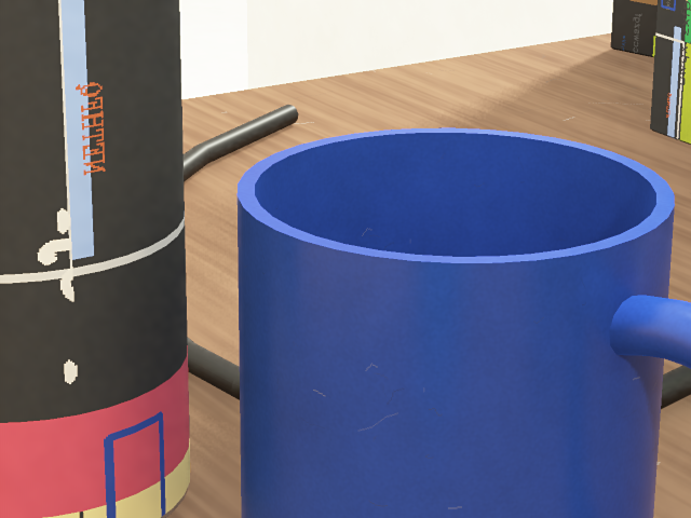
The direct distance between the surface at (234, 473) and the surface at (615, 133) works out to 28 centimeters.
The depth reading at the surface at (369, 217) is 37.3 centimeters.
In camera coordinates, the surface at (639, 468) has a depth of 33.3 centimeters.
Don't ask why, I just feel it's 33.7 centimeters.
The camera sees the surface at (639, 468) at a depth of 33.3 centimeters.
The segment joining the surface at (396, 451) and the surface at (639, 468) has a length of 4.6 centimeters.
